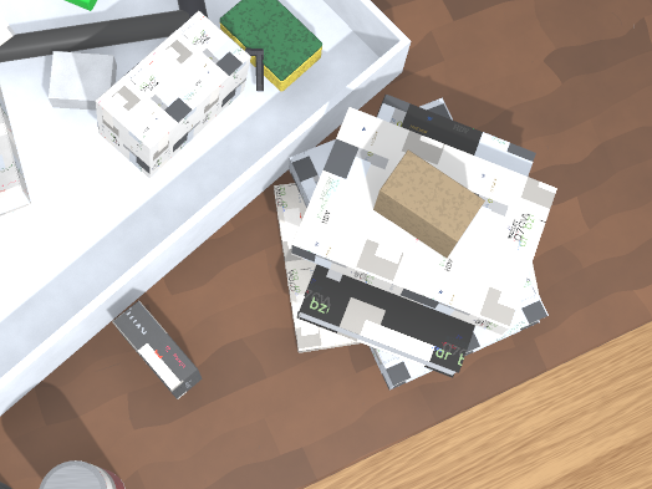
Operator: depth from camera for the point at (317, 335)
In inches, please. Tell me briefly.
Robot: Roughly 40.9 inches.
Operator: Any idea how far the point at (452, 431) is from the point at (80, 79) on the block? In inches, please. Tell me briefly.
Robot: It comes to 37.1 inches.
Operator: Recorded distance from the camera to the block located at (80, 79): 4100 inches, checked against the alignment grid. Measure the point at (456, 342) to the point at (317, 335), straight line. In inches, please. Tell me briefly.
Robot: Just about 5.6 inches.
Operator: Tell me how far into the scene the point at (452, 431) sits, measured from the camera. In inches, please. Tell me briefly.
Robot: Somewhere near 69.3 inches.
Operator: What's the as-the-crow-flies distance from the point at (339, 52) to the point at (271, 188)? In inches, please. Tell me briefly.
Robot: 6.4 inches
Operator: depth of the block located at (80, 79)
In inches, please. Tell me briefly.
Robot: I think there's been a mix-up: it looks like 42.3 inches, not 4100 inches.
